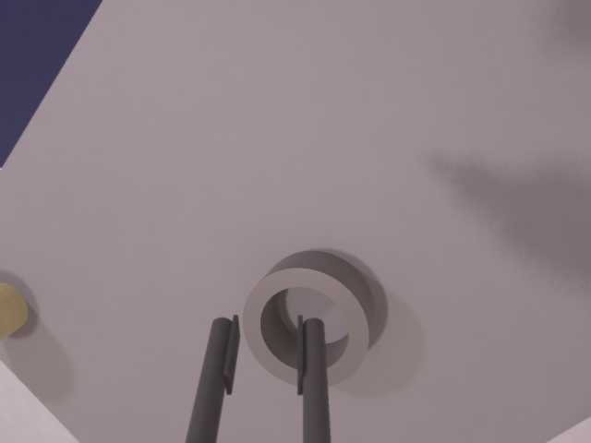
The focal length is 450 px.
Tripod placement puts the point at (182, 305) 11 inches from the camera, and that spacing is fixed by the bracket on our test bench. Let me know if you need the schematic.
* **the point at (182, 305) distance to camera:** 11 inches
